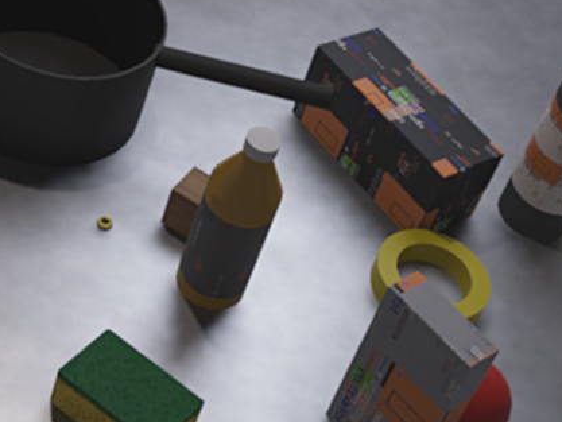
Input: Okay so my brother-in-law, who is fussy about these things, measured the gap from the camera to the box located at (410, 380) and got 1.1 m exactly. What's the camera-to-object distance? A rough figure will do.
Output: From what you told me, 1.1 m.
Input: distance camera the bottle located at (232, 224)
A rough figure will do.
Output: It's 1.2 m away.
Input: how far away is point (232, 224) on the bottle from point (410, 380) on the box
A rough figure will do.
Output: 0.2 m
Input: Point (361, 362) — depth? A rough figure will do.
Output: 1.1 m.
